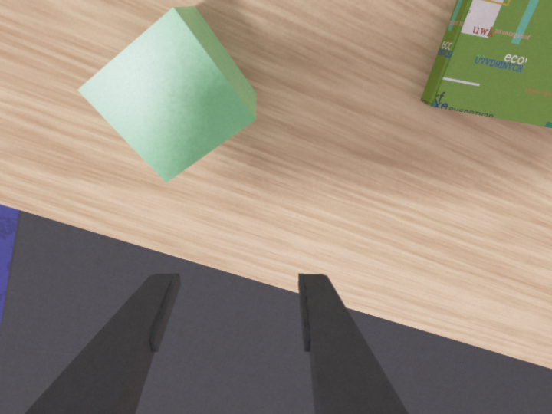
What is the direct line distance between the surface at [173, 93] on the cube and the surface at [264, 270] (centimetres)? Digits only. 10.7
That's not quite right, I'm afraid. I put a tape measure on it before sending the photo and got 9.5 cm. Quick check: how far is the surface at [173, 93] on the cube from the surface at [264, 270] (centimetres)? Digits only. 9.5
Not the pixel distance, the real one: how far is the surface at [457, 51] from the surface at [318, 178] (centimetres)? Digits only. 6.3
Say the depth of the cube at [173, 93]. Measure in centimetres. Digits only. 9.5
